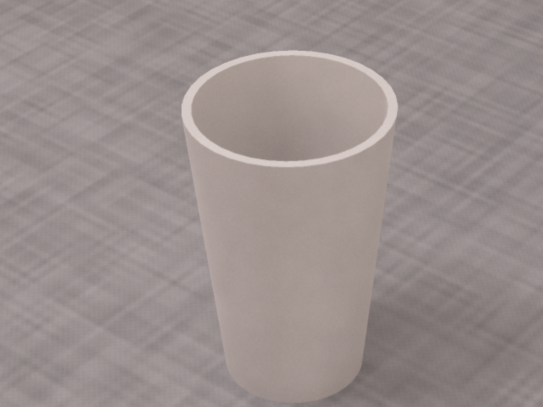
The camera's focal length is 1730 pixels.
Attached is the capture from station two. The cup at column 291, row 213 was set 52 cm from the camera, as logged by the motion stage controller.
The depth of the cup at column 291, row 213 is 52 cm.
